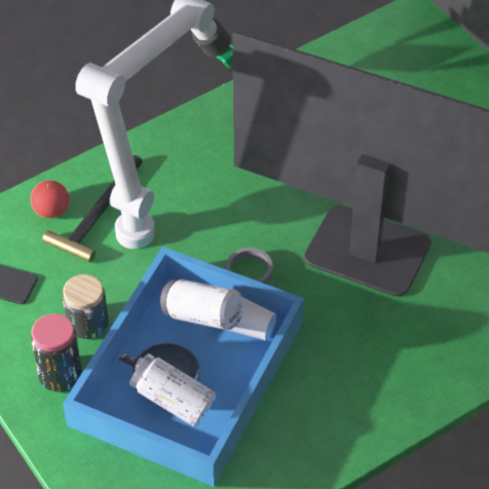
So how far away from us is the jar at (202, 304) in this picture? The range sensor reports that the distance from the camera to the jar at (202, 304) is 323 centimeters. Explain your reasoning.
Depth ≈ 323.0 cm, as given
There's nothing to calculate: the depth is 323.0 cm.
